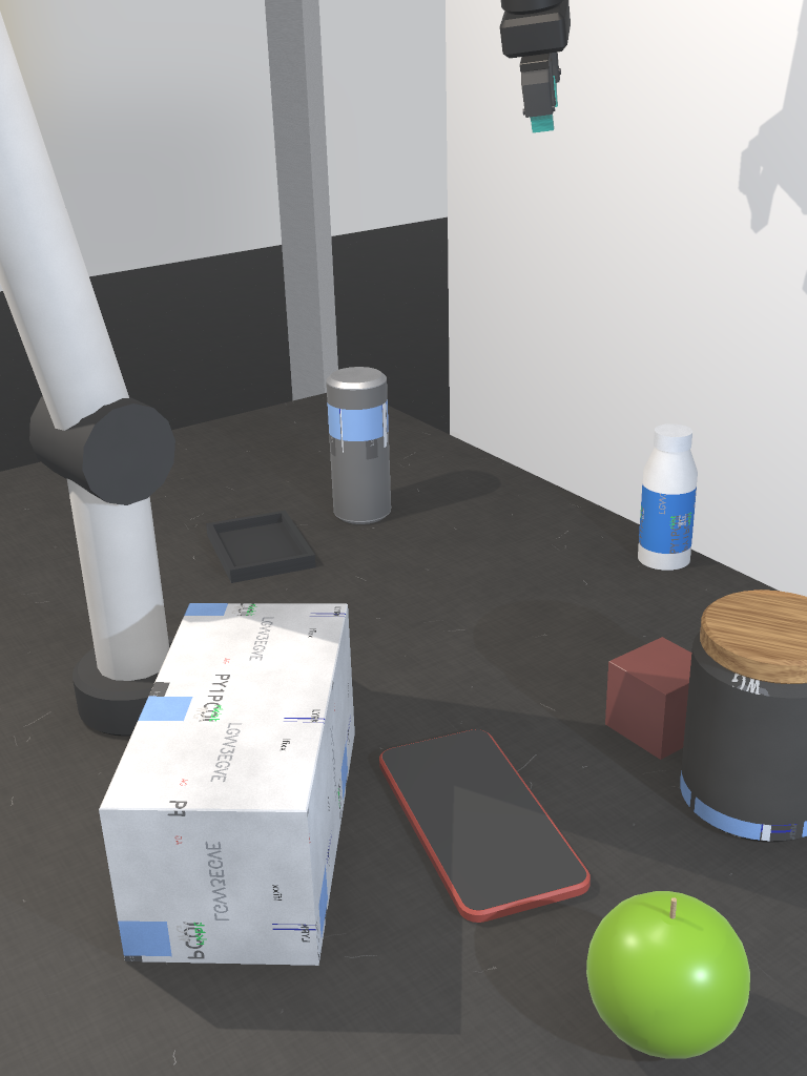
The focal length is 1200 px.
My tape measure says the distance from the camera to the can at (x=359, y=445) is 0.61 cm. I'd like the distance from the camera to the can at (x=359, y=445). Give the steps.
0.61 cm can't be right, so I'll go by the picture.
Real size ≈ 14.0 cm
Edges: (355, 367), (364, 523)
Apparent size = √((364 - 355)² + (523 - 367)²) = 156 px
Depth = focal length · real size / apparent size = 1200 · 14.0 / 156 = 107.7 cm
